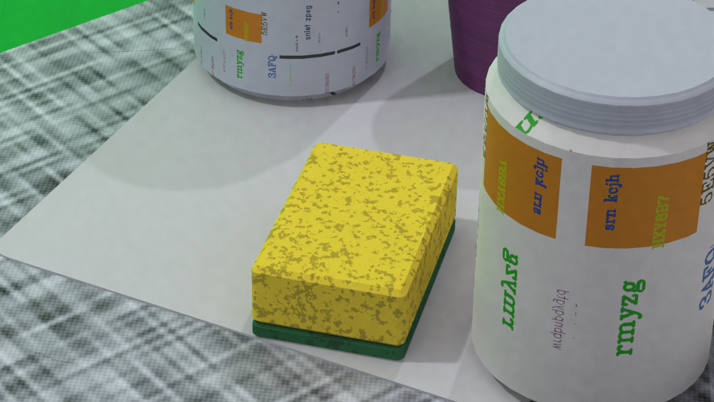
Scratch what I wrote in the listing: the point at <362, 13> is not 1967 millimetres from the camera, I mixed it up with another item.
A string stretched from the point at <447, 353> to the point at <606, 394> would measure 69 millimetres.
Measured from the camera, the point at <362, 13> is 964 millimetres away.
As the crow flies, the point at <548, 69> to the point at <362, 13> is 227 millimetres.
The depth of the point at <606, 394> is 798 millimetres.
